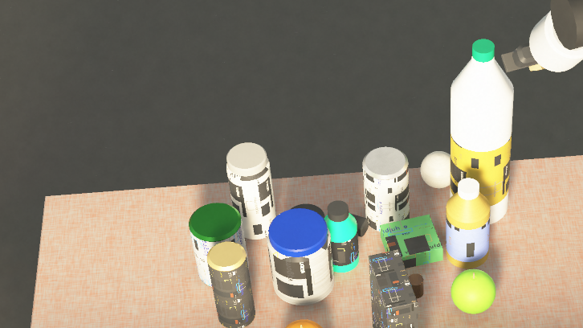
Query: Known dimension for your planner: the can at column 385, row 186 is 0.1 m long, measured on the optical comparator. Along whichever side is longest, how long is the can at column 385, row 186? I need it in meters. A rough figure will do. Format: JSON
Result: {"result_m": 0.1}
